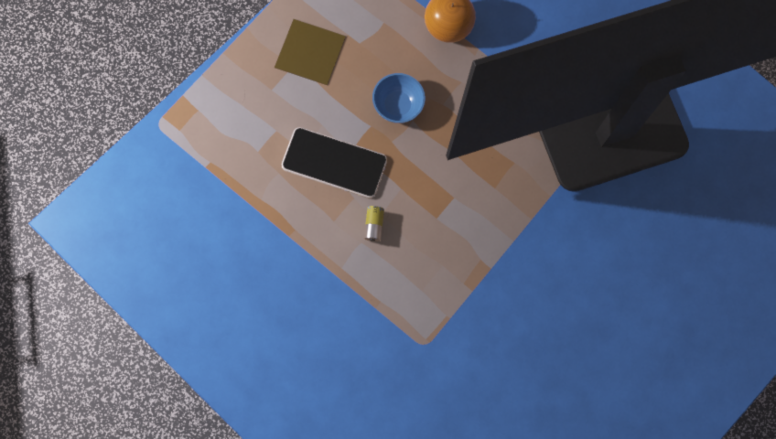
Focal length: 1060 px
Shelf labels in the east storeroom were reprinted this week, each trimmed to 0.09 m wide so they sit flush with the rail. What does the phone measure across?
0.07 m.
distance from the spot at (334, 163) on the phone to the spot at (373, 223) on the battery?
0.12 m.
